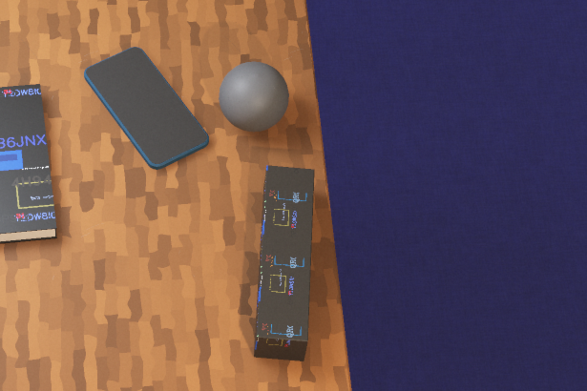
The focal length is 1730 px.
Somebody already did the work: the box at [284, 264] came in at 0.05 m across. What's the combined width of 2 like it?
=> 0.1 m
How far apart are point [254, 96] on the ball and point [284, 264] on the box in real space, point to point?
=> 0.19 m
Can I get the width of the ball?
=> 0.07 m
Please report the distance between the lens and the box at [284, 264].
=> 1.71 m
